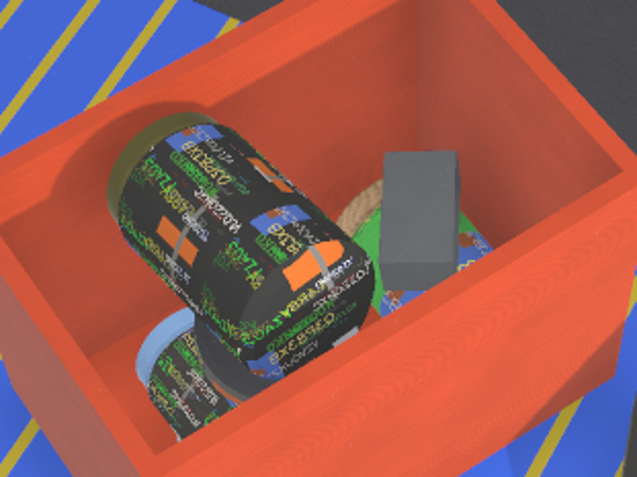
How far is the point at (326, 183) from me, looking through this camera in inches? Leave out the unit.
49.6
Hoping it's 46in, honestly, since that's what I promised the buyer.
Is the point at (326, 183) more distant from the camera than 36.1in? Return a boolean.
true
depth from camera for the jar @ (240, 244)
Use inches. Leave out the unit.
40.1
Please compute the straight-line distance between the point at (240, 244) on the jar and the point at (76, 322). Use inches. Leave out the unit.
8.7
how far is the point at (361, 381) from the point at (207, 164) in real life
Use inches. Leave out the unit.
5.4
